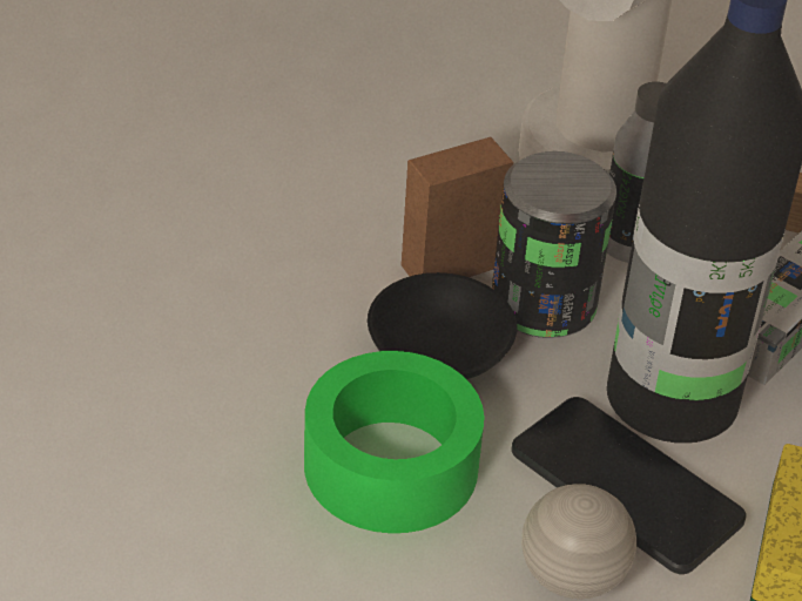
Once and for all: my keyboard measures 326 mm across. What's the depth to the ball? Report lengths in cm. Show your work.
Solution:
Actual span ≈ 6.4 cm
Edge pixels: (532, 572), (625, 510)
Span in the image = √((625 - 532)² + (572 - 510)²) = 112 px
Focal length ≈ 1770 px
Distance from the camera = focal length × actual span / span in the image = 1770 × 6.4 / 112 = 101.1 cm
